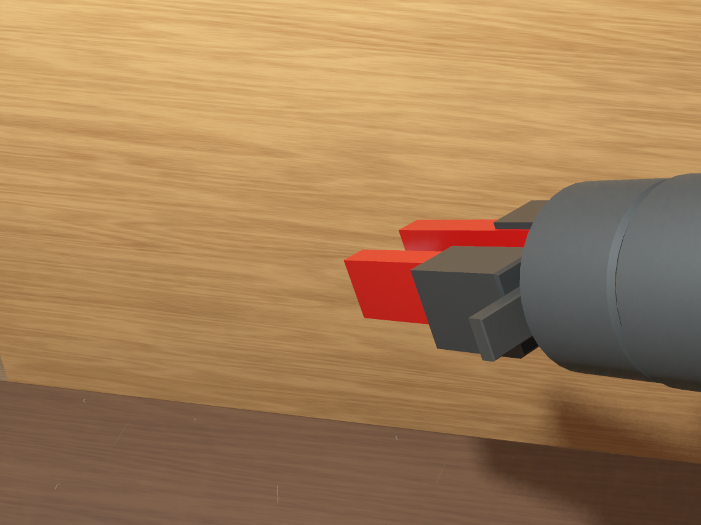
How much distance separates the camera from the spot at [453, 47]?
23.2in.
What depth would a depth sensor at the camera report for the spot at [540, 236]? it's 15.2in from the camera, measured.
15.2in.
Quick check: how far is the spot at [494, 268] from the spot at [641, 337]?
2.4in.
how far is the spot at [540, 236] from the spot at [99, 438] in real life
15.3in.
